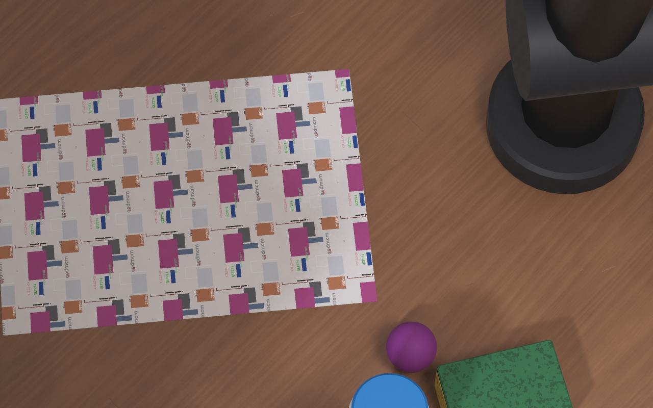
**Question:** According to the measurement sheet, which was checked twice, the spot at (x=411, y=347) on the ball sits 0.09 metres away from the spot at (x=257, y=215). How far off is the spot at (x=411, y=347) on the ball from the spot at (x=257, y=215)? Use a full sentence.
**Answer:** As the crow flies, the spot at (x=411, y=347) on the ball to the spot at (x=257, y=215) is 0.09 metres.

